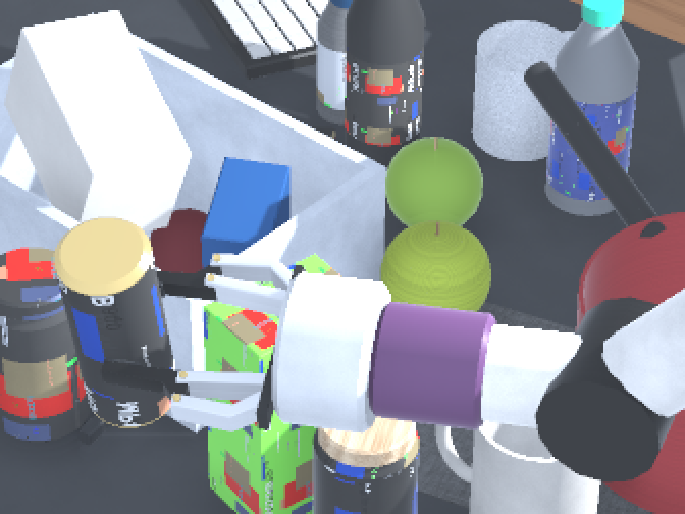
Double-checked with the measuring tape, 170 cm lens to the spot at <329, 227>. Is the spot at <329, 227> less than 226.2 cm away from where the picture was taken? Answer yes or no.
Yes
